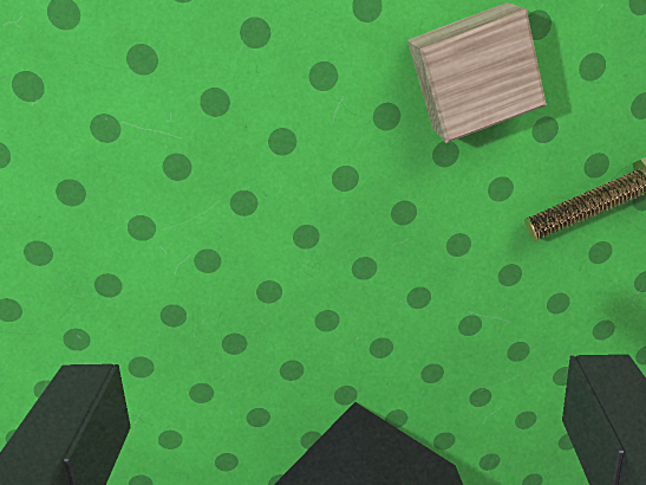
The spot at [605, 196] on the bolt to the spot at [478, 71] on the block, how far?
Around 3.5in.
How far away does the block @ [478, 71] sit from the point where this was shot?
Around 10.7in.
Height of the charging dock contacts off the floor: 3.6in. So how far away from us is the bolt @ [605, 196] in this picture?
Around 12.3in.
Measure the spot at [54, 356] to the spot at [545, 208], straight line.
Around 9.4in.
